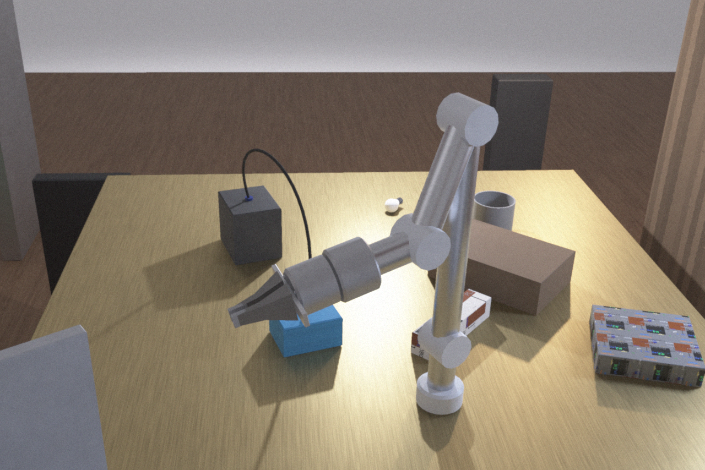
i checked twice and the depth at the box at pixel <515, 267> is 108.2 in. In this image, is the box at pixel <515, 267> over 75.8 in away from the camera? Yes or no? Yes
